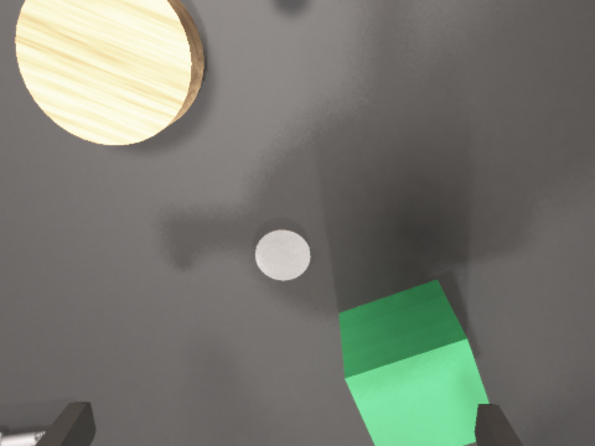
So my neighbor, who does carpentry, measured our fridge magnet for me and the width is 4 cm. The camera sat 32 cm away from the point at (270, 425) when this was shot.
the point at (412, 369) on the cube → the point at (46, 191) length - 20 cm
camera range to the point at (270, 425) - 32 cm
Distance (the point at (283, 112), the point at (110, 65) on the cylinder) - 8 cm
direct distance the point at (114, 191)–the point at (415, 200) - 16 cm
